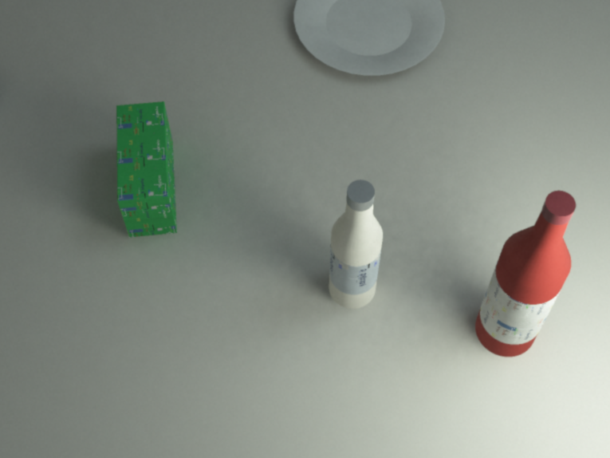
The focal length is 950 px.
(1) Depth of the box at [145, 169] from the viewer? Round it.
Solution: Approx. 1.2 m
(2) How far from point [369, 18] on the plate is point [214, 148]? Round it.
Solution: Approx. 0.33 m
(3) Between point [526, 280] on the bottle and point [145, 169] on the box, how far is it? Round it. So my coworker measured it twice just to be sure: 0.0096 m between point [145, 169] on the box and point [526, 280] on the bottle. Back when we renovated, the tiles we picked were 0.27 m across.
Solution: Roughly 0.5 m. The 0.0096 m figure must have the wrong number or unit.
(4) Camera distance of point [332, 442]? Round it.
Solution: Approx. 1.12 m
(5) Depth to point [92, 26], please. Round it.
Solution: Approx. 1.44 m
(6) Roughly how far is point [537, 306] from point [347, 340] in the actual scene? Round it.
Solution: Approx. 0.25 m
